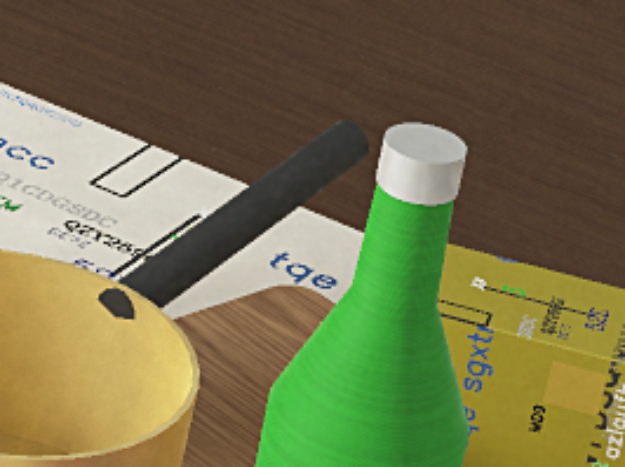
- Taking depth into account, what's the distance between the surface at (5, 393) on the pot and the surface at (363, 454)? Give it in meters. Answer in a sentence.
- I get 0.35 m.
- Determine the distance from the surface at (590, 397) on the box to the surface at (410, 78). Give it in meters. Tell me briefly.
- Estimated: 1.84 m.
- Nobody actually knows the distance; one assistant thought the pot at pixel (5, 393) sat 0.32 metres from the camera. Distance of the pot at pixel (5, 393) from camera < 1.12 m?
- no
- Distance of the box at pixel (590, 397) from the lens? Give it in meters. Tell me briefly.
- Around 1.61 m.
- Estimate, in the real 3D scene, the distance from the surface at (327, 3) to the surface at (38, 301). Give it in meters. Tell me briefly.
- 1.97 m or so.
